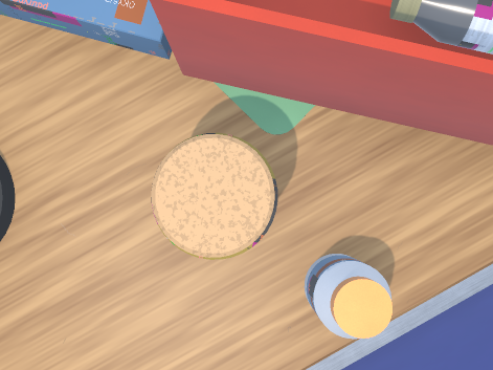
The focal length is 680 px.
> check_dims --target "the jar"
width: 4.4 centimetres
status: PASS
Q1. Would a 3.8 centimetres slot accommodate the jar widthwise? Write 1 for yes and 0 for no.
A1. 0

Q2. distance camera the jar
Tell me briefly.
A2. Seen from the camera, the jar lies at a depth of 24.1 centimetres.

